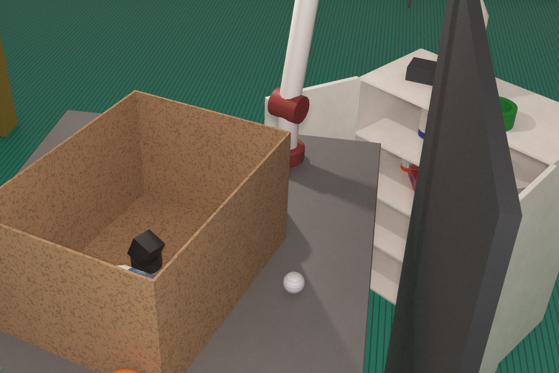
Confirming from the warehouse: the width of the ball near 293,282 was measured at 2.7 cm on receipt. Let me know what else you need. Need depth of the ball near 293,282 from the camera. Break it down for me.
True size ≈ 2.7 cm (your figure)
Opposite edges: (283, 282), (304, 282)
Apparent size = 304 − 283 = 21 px
Focal length ≈ 740 px
Distance = focal length × true size / apparent size = 740 × 2.7 / 21 = 95.1 cm
